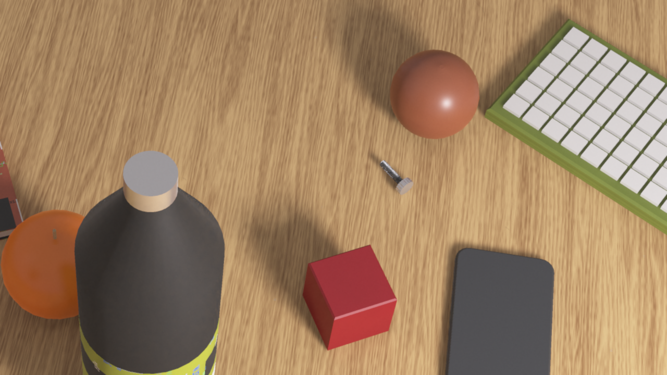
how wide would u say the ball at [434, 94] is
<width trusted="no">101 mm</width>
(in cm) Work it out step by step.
Distance from the camera ≈ 122.1 cm
Edges: (391, 83), (477, 105)
Apparent span = √((477 − 391)² + (105 − 83)²) = 89 px
Focal length ≈ 1540 px
Physical span = distance from the camera × apparent span ÷ focal length = 122.1 × 89 ÷ 1540 = 7.1 cm
